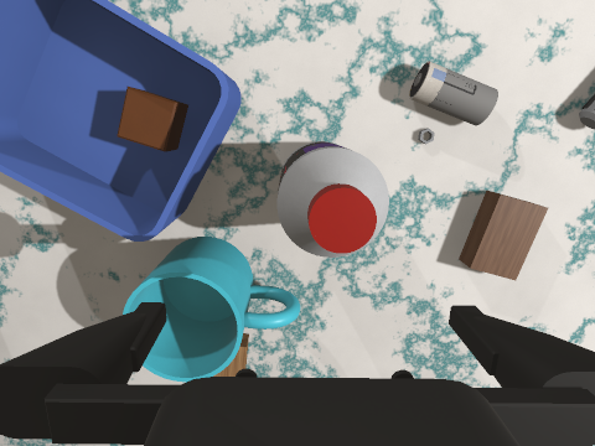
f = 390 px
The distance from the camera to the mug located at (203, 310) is 31.7 centimeters.
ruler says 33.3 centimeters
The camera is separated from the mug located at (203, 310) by 33.3 centimeters.
